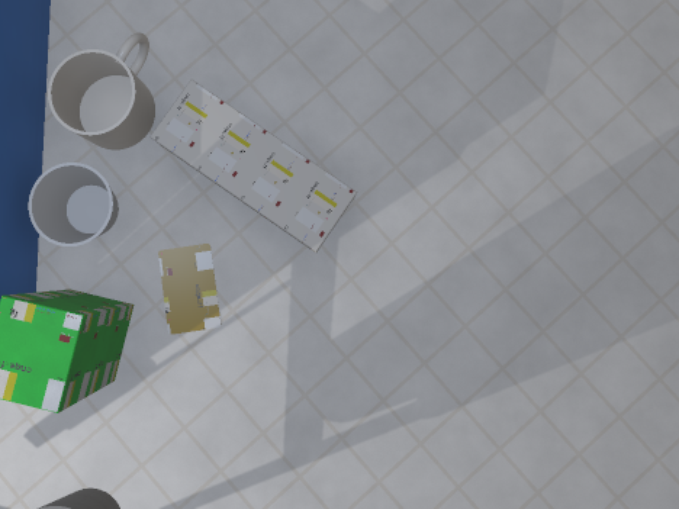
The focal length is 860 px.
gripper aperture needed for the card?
Roughly 2.1 inches.

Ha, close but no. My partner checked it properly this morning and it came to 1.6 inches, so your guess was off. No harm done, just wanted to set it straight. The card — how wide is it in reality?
1.6 inches wide.

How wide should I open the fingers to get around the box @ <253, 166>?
2.1 inches

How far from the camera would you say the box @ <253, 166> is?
Depth: 24.7 inches.

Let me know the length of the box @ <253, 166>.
It's 5.9 inches long.

